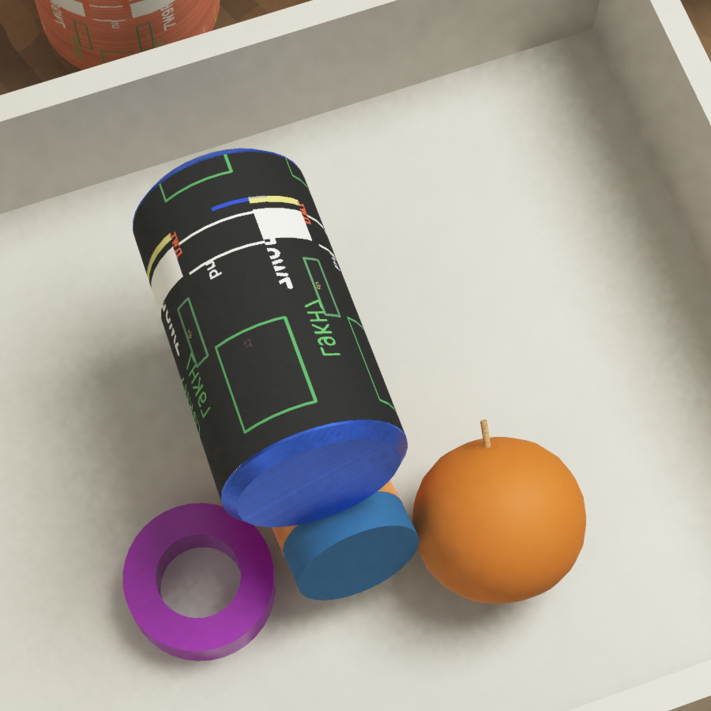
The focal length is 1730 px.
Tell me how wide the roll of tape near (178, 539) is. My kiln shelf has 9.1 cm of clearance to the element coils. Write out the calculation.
Depth ~ 64.9 cm
Edge pixels: (126, 598), (272, 565)
Size in the image = sqrt((272 - 126)**2 + (598 - 565)**2) = 150 px
True size = depth * size in the image / focal length = 64.9 * 150 / 1730 = 5.6 cm
